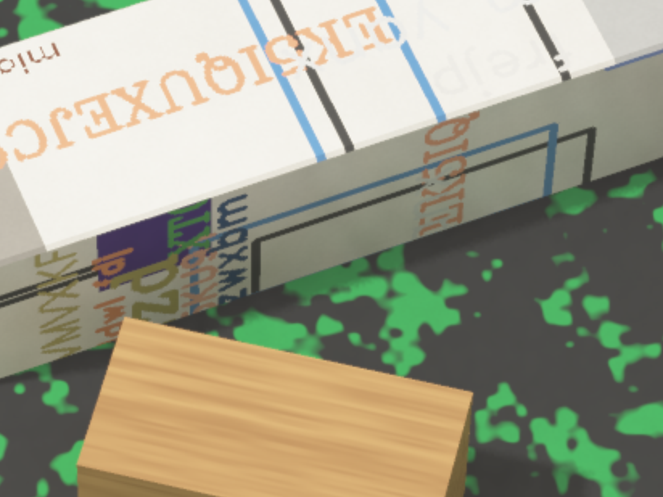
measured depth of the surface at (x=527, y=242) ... 33 in
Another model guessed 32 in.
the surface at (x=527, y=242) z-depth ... 33 in
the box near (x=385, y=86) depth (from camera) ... 32 in
